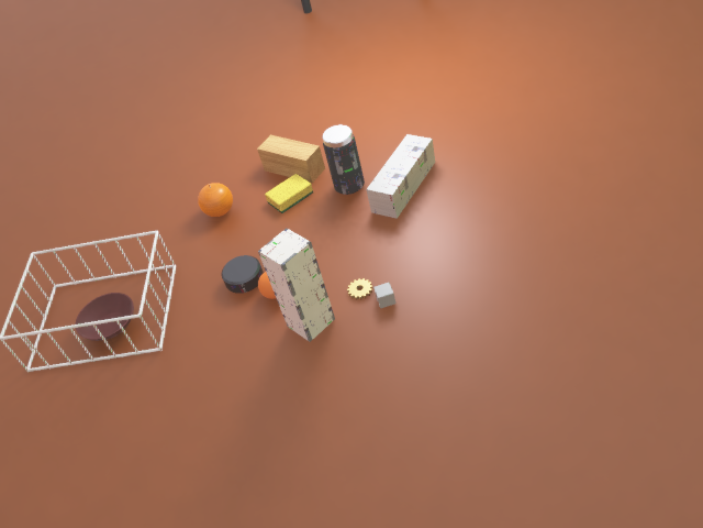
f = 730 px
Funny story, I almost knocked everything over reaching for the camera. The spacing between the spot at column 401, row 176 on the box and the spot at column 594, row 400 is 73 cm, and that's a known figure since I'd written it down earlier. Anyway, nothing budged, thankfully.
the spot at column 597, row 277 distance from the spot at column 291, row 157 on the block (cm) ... 85
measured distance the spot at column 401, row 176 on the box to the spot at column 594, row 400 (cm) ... 73
